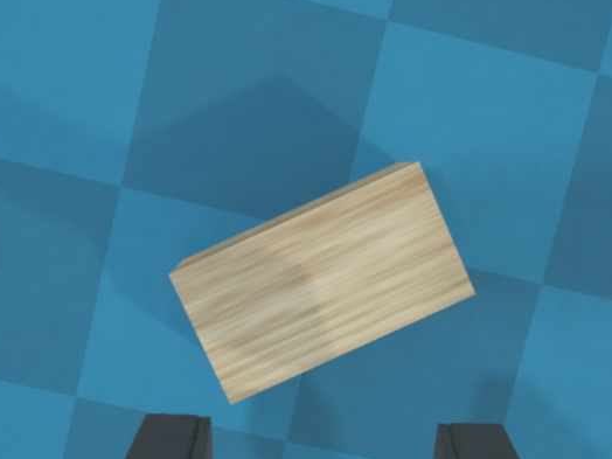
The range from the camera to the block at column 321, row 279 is 14.3cm.
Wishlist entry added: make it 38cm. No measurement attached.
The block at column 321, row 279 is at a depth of 14.3cm.
